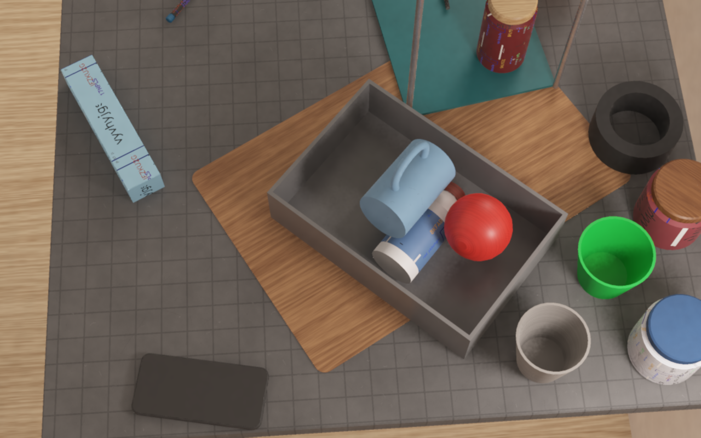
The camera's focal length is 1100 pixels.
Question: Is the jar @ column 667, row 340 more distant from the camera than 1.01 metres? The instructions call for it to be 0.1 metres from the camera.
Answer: yes

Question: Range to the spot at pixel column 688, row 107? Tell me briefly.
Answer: Depth: 1.76 metres.

